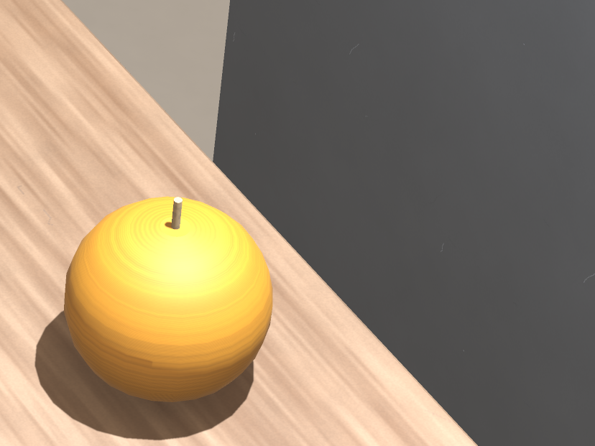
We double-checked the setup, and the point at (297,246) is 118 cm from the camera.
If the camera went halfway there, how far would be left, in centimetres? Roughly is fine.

59 cm

